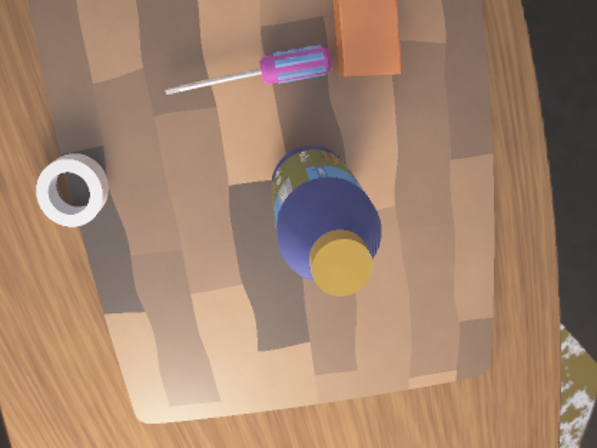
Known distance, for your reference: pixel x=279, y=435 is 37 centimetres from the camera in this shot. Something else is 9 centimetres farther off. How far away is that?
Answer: 46 centimetres
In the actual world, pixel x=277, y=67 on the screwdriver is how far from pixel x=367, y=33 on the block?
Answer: 4.7 centimetres
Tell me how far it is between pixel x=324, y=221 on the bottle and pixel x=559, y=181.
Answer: 61.8 centimetres
